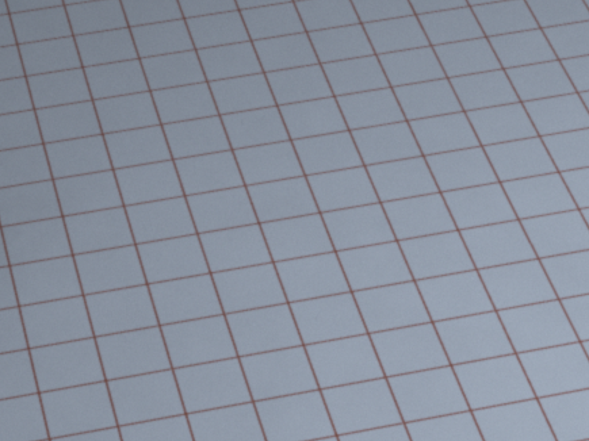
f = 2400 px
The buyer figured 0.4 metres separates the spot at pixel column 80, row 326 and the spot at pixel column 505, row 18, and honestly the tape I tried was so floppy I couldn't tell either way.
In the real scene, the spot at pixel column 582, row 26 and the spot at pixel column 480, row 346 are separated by 0.4 metres, point to point.
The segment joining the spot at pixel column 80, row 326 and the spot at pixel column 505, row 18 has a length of 0.5 metres.
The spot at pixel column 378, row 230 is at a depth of 1.6 metres.
